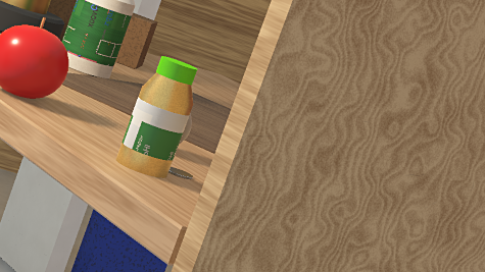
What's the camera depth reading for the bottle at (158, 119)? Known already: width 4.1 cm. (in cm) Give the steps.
Actual span = 4.1 cm (your figure)
Edges: (135, 108), (185, 126)
Span in pixels = √((185 − 135)² + (126 − 108)²) = 53 px
Focal length ≈ 1190 px
Depth = focal length × actual span / span in pixels = 1190 × 4.1 / 53 = 92.1 cm
